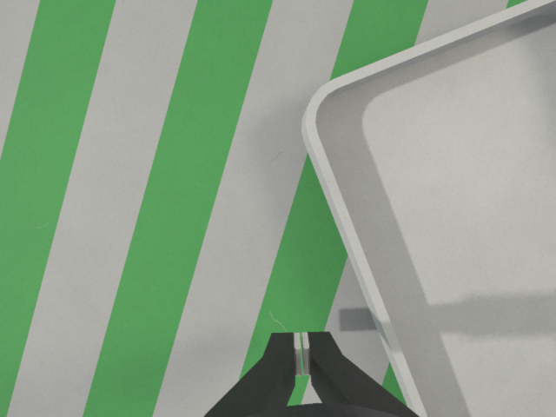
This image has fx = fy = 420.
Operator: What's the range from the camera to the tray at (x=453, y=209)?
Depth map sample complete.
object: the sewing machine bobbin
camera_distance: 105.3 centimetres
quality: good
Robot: 16.9 centimetres.
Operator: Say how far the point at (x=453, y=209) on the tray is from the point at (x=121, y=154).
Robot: 13.5 centimetres.
